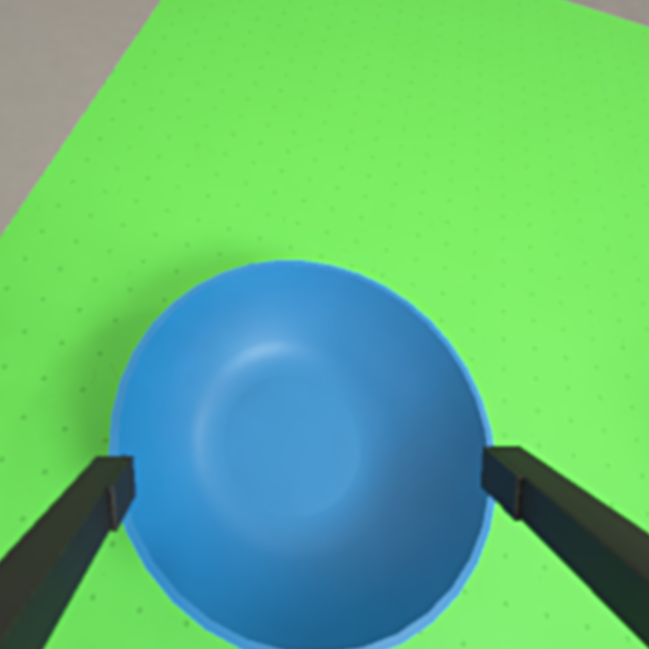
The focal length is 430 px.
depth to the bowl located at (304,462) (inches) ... 8
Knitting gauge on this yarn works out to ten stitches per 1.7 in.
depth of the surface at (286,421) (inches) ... 8
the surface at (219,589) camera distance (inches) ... 6
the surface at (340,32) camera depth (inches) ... 14
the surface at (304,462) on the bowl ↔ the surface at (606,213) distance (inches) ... 12
